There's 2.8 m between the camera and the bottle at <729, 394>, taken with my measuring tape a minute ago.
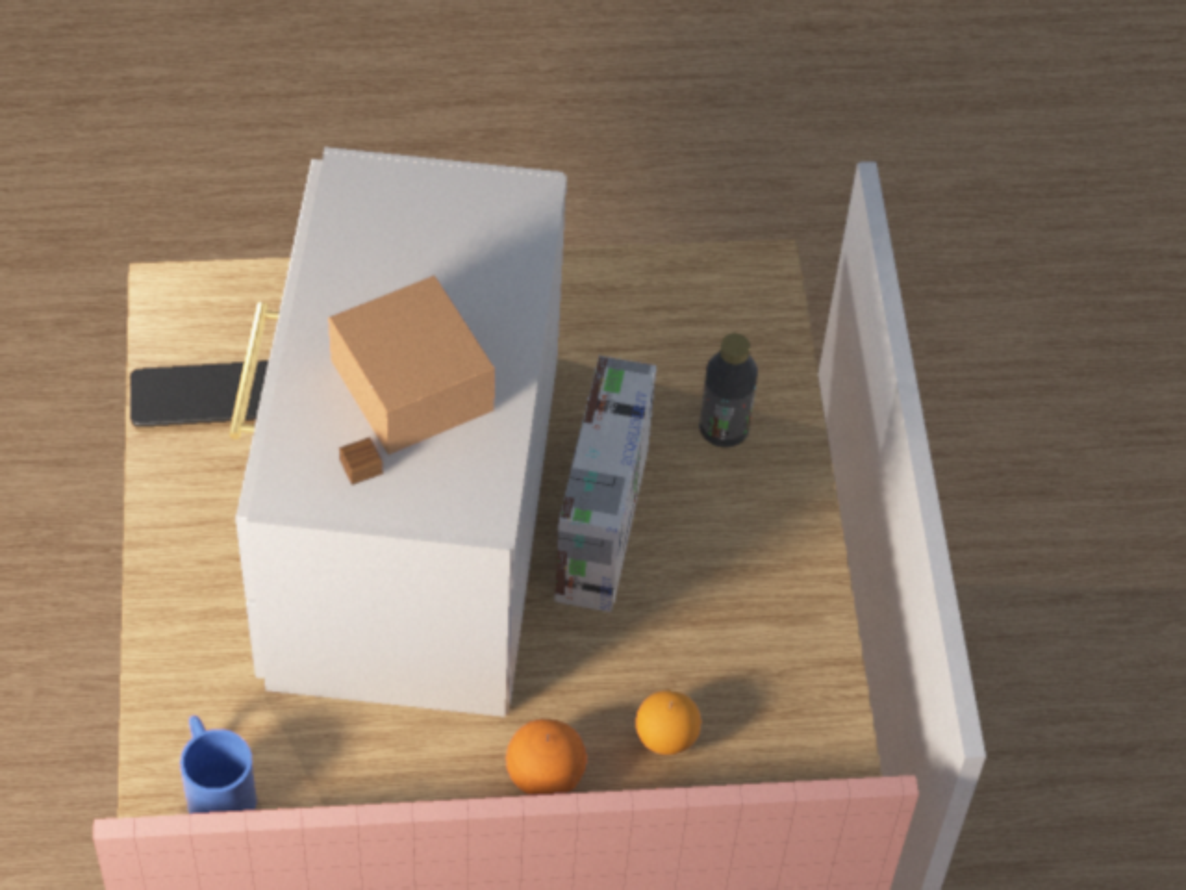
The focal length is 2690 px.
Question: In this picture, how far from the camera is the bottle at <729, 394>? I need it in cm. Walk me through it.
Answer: Depth ≈ 280.0 cm (given)
There's nothing to calculate: the depth is 280.0 cm.
